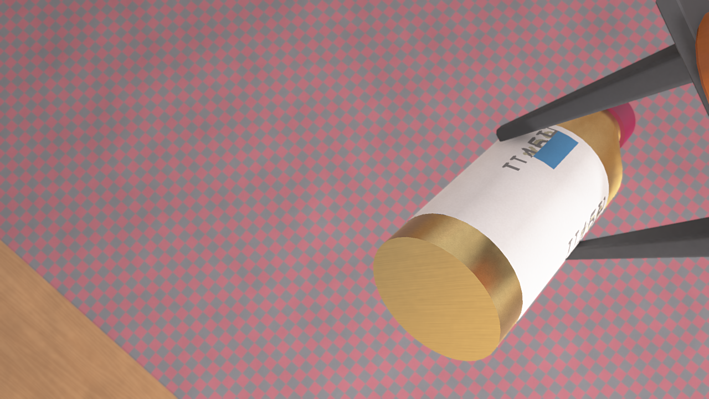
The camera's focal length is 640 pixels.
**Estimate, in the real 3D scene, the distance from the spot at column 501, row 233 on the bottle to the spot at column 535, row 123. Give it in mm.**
52

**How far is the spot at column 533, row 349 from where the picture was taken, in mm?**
559

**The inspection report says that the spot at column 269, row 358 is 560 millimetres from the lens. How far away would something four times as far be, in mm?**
2240

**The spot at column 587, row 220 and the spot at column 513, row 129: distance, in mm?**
44

